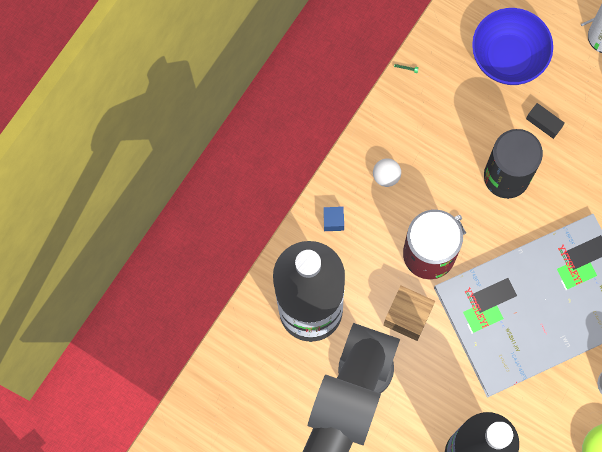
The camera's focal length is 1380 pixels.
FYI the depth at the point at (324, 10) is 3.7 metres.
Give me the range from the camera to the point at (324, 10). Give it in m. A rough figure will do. It's 3.7 metres, as stated.
